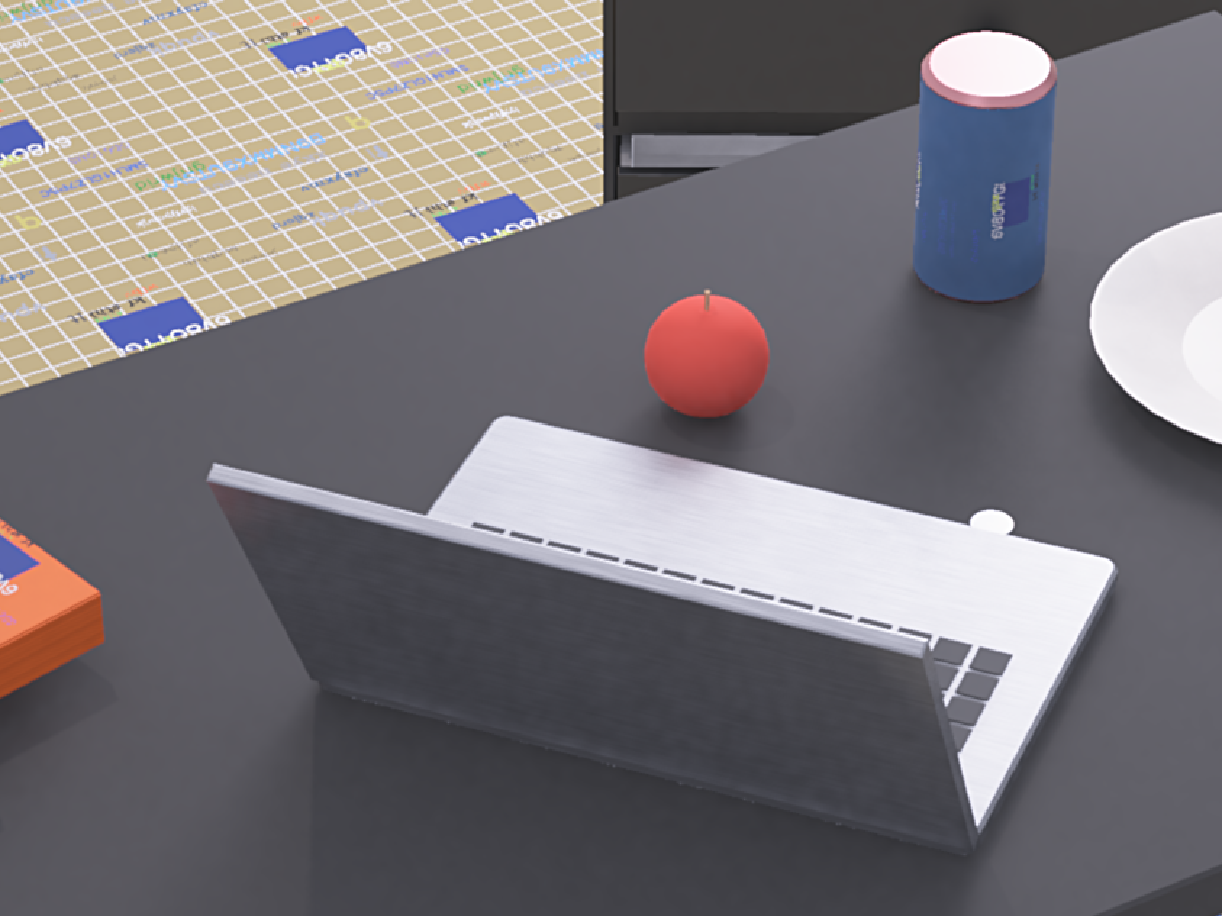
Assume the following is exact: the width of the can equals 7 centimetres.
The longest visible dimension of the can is 15 centimetres.
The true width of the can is 7 centimetres.
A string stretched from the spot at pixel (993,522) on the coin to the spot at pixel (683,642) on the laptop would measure 36 centimetres.
